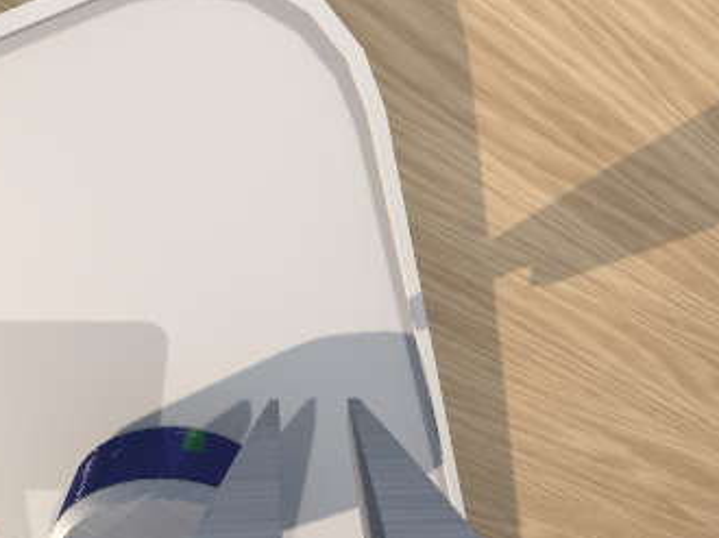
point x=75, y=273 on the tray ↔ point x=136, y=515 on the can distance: 8.1 centimeters
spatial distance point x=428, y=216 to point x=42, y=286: 12.3 centimeters
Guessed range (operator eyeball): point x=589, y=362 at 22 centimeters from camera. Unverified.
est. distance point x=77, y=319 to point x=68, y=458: 6.5 centimeters
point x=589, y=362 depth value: 20.1 centimeters
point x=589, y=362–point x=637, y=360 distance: 1.8 centimeters
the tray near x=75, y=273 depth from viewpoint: 14.5 centimeters
